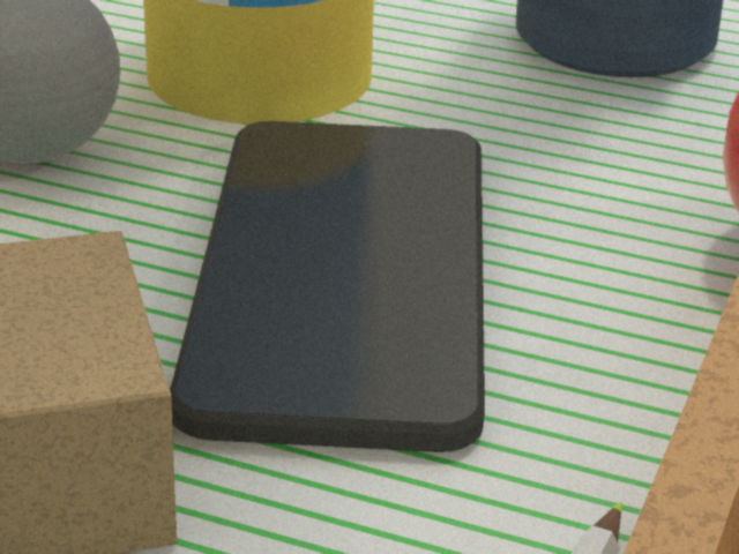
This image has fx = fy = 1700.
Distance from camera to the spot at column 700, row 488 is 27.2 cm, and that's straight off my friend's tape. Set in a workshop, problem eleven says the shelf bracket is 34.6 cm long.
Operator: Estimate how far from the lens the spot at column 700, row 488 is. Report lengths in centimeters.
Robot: 27.2 cm
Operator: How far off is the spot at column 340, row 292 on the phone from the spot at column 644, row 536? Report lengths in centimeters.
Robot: 19.3 cm
